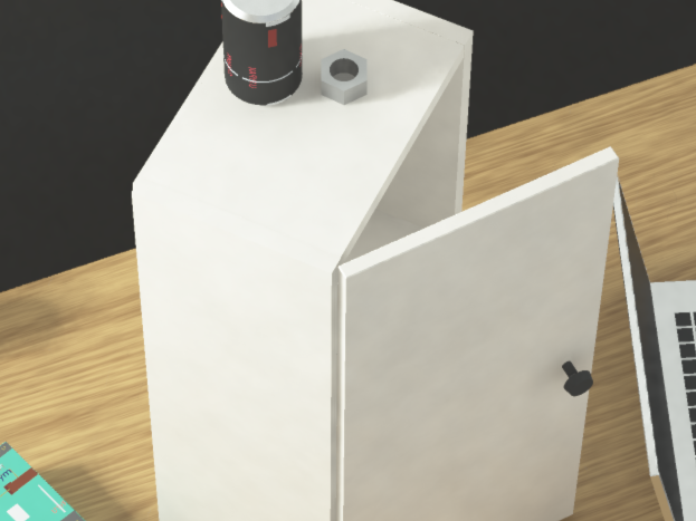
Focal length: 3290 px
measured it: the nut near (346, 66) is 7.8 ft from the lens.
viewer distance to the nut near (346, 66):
7.8 ft.
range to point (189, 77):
10.3 ft.
